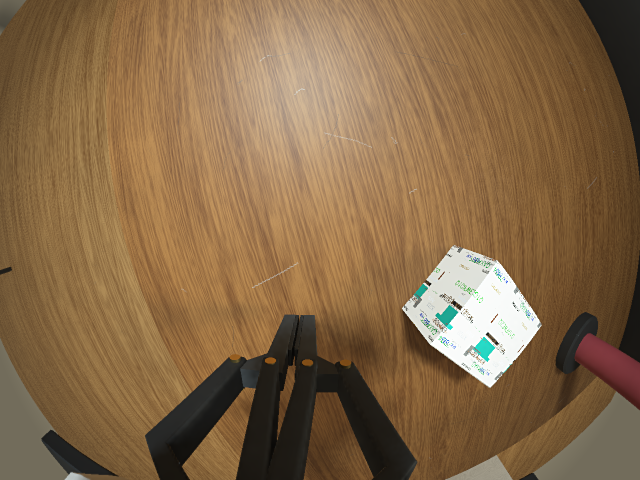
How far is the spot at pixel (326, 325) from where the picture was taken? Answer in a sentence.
In camera coordinates, the spot at pixel (326, 325) has a depth of 17.8 centimeters.
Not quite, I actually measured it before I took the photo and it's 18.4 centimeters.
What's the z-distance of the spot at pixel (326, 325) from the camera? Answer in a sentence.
The z-distance from the camera to the spot at pixel (326, 325) is 18.4 centimeters.
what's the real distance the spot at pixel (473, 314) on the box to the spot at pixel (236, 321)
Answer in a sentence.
In the real scene, the spot at pixel (473, 314) on the box and the spot at pixel (236, 321) are separated by 16.9 centimeters, point to point.
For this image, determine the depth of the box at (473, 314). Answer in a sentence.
Relative to the camera, the box at (473, 314) sits at a depth of 12.6 centimeters.
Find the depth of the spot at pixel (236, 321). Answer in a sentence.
The spot at pixel (236, 321) sits 18.2 centimeters from the camera.
